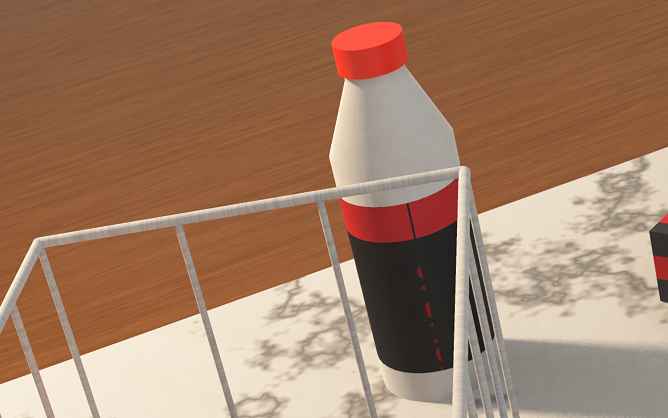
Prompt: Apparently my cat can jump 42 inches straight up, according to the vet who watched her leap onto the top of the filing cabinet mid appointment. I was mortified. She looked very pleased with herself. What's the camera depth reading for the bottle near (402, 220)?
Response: 28.4 inches from the camera.

